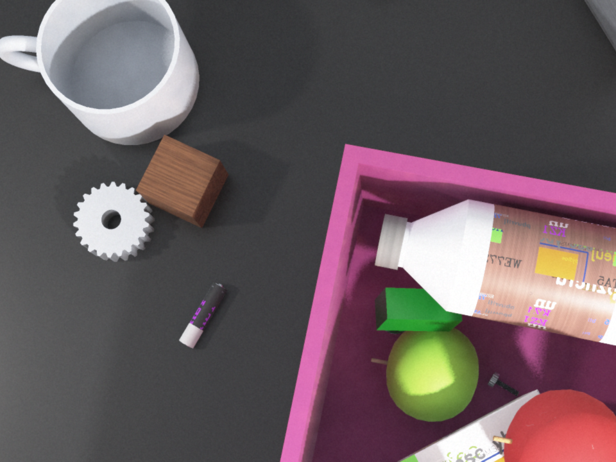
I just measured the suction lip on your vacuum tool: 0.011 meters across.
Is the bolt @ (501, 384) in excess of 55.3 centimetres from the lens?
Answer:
yes
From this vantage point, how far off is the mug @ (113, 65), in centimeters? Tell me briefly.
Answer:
Approximately 80.4 centimetres.
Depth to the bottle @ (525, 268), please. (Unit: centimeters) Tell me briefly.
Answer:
Roughly 63.4 centimetres from the viewpoint.
